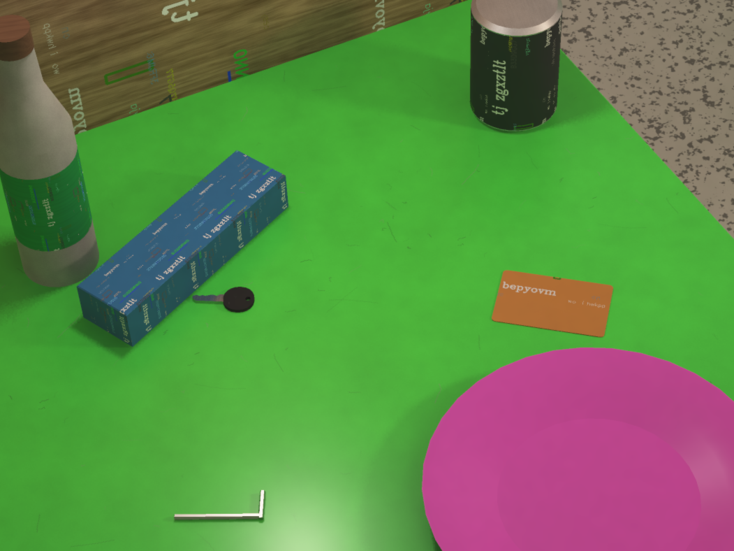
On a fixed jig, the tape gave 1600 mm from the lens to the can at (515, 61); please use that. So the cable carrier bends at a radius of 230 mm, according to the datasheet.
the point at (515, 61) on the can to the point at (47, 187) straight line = 432 mm
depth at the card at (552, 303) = 1516 mm
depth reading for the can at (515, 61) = 1600 mm
